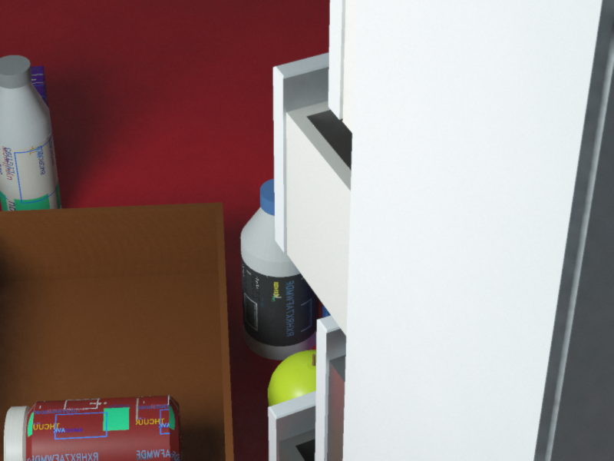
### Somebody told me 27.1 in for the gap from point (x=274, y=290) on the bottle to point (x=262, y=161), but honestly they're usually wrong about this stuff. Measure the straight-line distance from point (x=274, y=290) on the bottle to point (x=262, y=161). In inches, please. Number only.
10.8

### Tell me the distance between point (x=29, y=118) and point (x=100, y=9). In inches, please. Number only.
15.4

